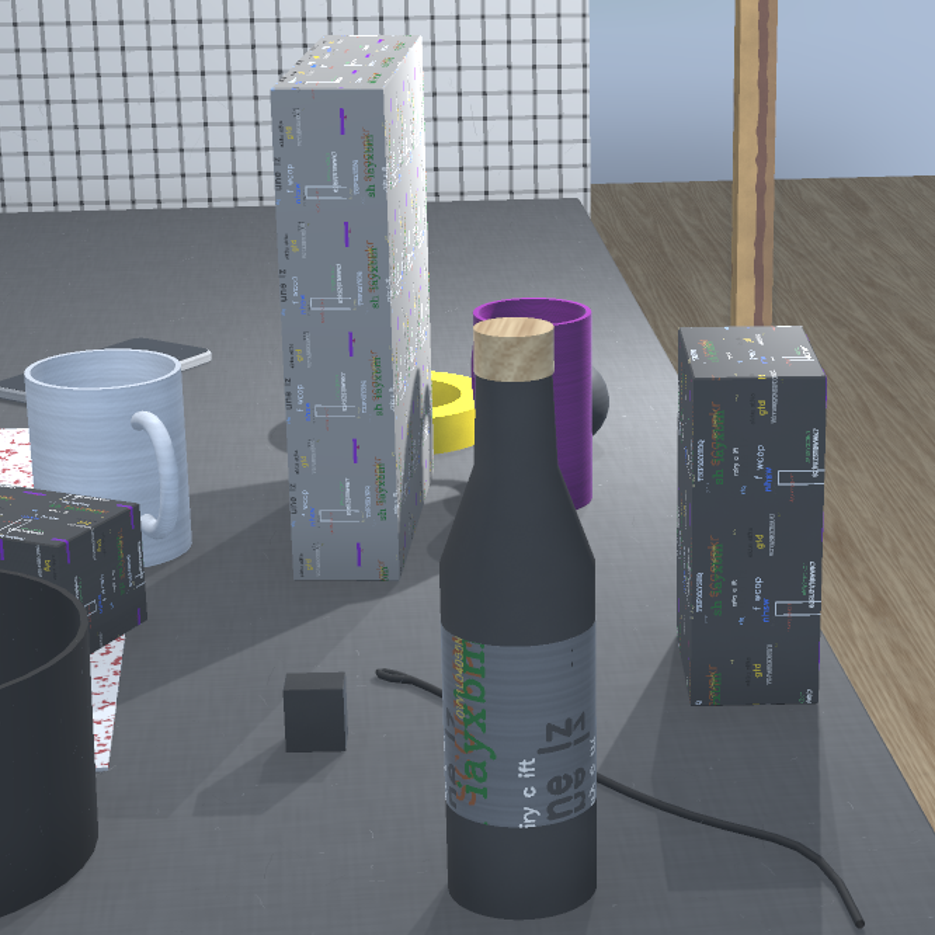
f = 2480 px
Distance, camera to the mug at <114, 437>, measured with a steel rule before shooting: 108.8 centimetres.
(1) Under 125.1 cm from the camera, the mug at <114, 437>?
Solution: yep
